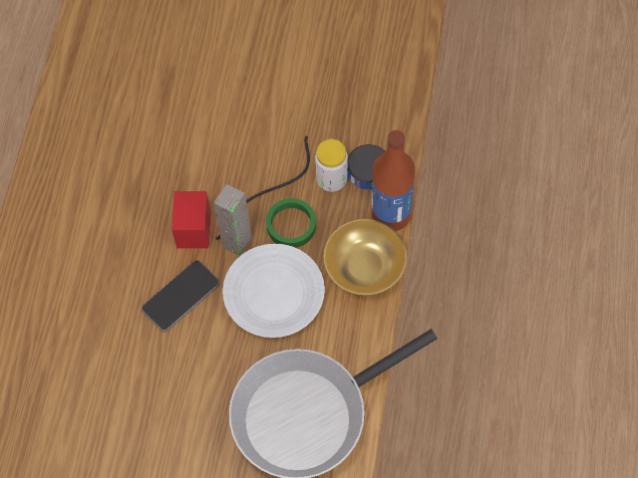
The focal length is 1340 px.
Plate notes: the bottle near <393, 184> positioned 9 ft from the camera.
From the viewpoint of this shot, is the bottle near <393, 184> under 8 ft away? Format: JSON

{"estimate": false}

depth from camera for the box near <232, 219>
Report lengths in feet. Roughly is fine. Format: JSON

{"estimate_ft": 9}

